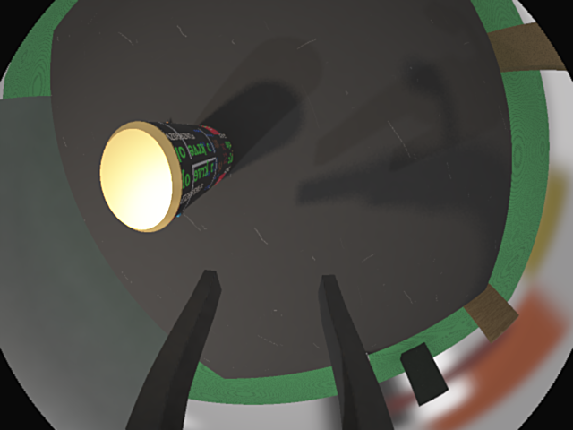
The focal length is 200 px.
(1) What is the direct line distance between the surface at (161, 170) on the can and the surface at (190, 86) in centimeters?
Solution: 15.1 cm
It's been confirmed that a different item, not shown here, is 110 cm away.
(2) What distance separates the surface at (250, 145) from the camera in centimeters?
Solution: 19.5 cm
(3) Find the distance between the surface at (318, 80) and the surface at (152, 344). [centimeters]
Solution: 84 cm
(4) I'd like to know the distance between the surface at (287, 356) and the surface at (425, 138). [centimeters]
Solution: 46.6 cm
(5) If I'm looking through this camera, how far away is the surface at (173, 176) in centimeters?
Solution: 8.5 cm
